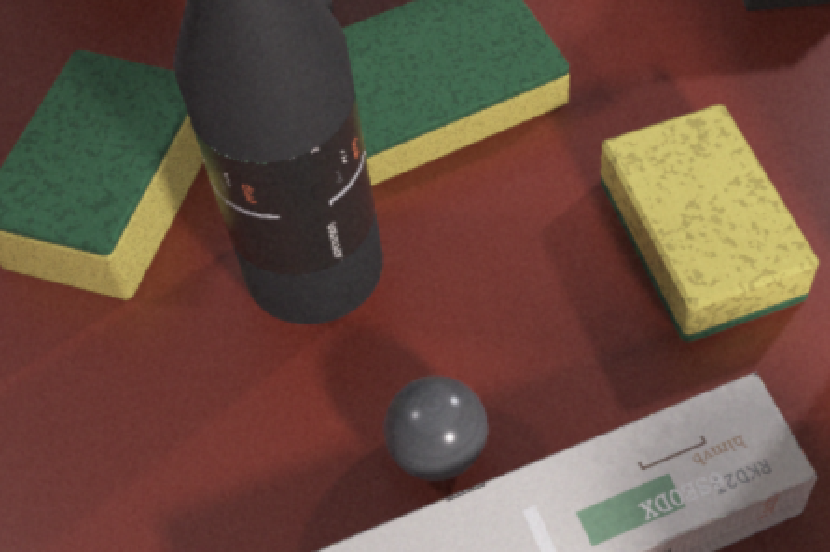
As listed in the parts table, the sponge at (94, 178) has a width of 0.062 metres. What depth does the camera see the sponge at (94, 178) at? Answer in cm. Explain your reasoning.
Actual size ≈ 6.2 cm (your figure)
Edges: (21, 134), (173, 214)
Apparent size = √((173 − 21)² + (214 − 134)²) = 172 px
Focal length ≈ 1340 px
Distance = focal length × actual size ÷ apparent size = 1340 × 6.2 ÷ 172 = 48.3 cm
